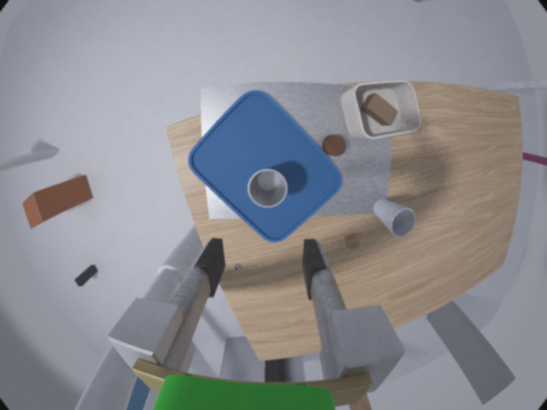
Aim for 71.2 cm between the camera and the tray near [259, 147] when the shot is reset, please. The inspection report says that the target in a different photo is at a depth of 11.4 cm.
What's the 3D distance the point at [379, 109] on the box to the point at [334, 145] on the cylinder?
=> 13.6 cm
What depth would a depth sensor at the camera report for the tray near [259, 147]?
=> 45.2 cm
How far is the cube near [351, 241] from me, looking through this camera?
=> 50.1 cm
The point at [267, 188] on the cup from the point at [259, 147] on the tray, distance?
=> 9.6 cm
